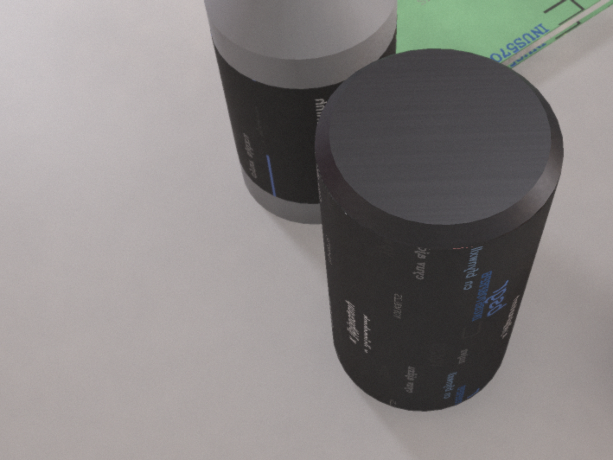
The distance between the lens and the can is 219 mm.
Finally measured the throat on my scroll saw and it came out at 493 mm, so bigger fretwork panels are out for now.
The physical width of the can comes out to 64 mm.
